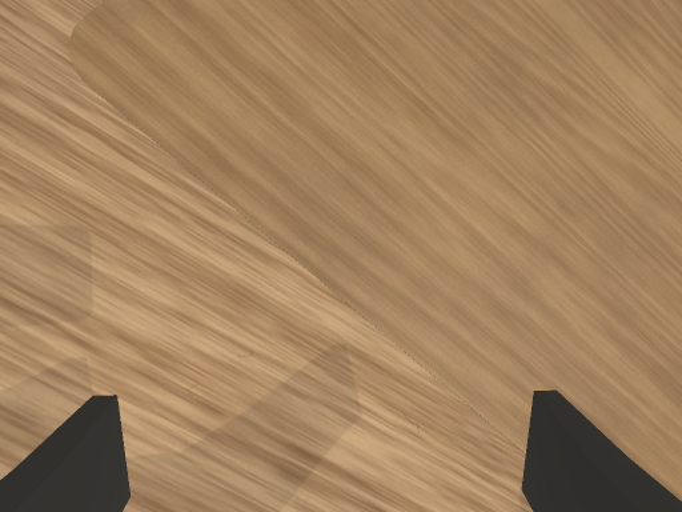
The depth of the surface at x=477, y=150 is 190 millimetres.
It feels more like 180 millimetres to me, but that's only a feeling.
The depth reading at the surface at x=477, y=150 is 190 millimetres.
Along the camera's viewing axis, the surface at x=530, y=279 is 187 millimetres out.
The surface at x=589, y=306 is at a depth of 193 millimetres.
